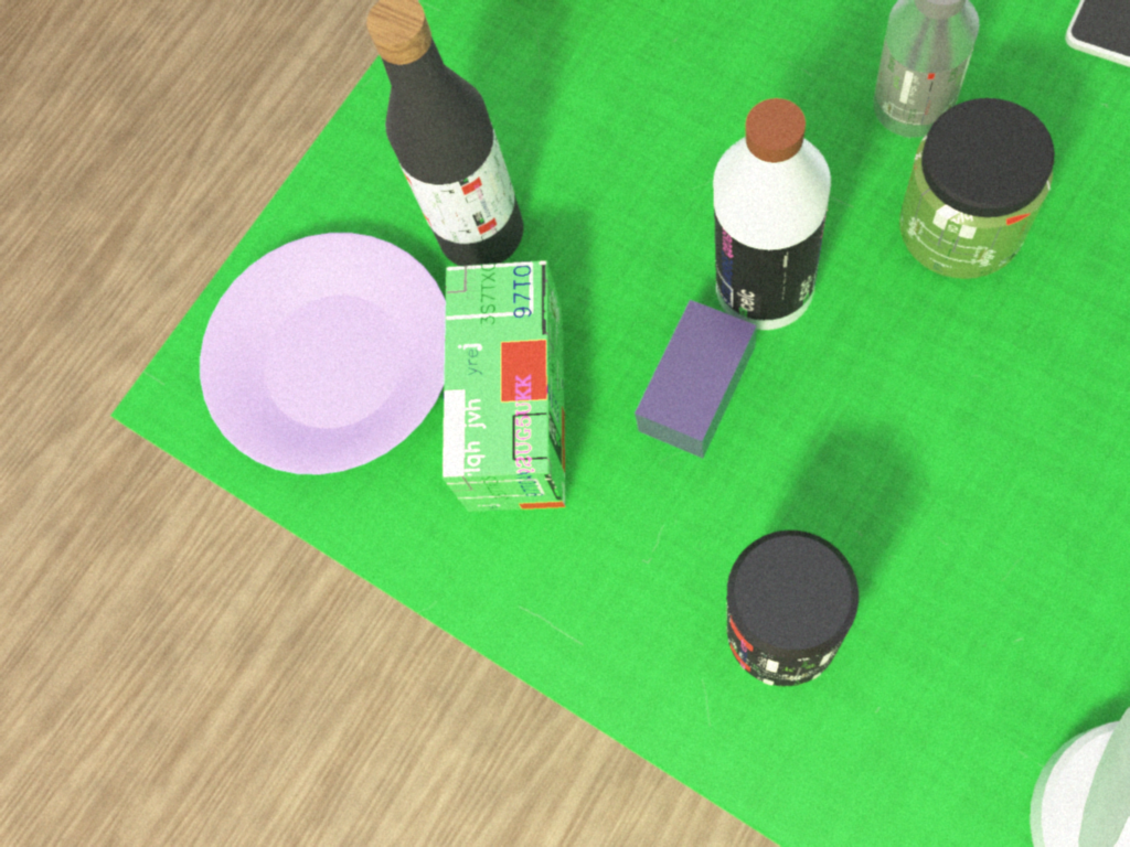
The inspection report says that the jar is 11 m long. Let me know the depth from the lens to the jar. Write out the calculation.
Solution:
11 m can't be right, so I'll go by the picture.
Physical span ≈ 11.1 cm
Edges: (934, 270), (1015, 103)
Span in the image = √((1015 − 934)² + (270 − 103)²) = 186 px
Focal length ≈ 1250 px
Depth = focal length × physical span / span in the image = 1250 × 11.1 / 186 = 74.6 cm
